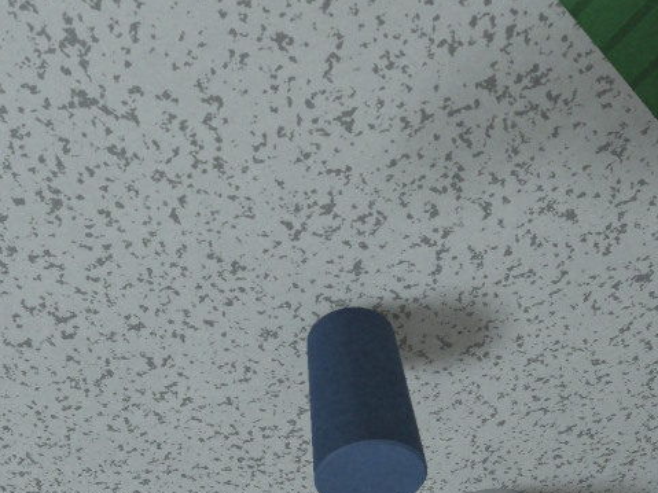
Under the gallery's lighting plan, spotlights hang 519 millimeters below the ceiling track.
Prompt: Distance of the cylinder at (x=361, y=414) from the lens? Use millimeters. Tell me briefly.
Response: It's about 209 millimeters away.

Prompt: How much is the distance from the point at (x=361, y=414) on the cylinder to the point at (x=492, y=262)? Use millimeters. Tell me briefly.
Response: The distance is about 94 millimeters.

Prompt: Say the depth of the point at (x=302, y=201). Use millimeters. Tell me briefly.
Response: About 231 millimeters from the camera.

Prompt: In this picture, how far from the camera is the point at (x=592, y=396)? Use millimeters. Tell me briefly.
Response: Close to 308 millimeters.

